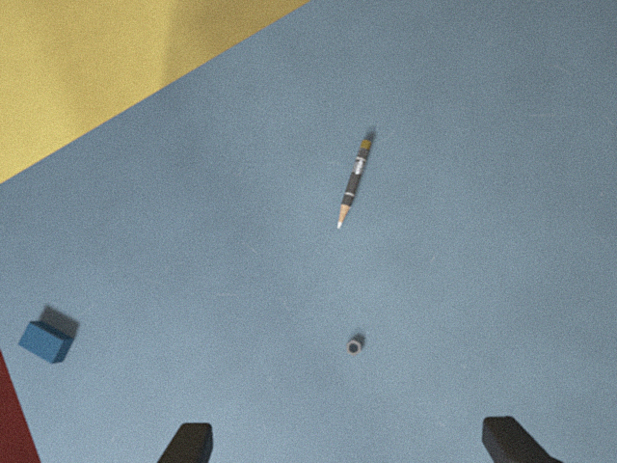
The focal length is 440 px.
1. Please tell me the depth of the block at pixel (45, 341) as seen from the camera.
The camera is 17.2 in from the block at pixel (45, 341).
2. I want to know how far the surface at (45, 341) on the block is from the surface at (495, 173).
That's roughly 18.5 in.
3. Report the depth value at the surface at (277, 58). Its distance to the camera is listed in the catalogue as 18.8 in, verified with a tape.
That's 18.8 in.
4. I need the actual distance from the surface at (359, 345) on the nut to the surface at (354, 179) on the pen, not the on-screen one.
6.2 in
